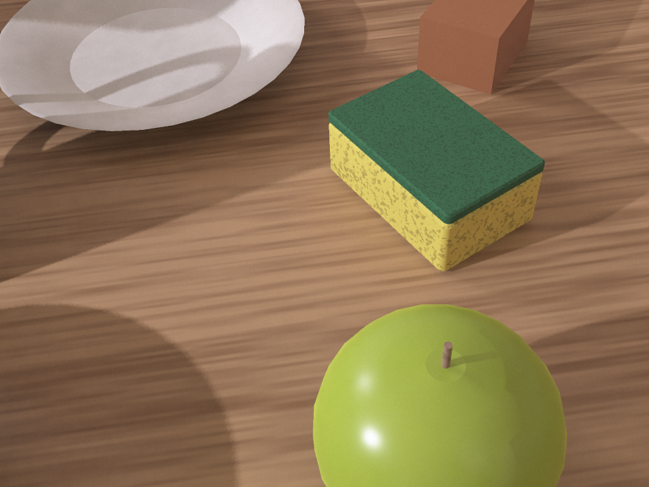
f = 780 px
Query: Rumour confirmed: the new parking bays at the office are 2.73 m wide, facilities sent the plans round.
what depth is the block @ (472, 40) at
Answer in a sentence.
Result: Measured from the camera, the block @ (472, 40) is 0.417 m away.
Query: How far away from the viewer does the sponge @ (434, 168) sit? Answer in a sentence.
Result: The camera is separated from the sponge @ (434, 168) by 0.341 m.
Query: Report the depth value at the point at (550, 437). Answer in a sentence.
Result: Measured from the camera, the point at (550, 437) is 0.229 m away.
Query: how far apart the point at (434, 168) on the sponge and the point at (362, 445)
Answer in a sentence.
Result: The point at (434, 168) on the sponge and the point at (362, 445) are 0.152 m apart.
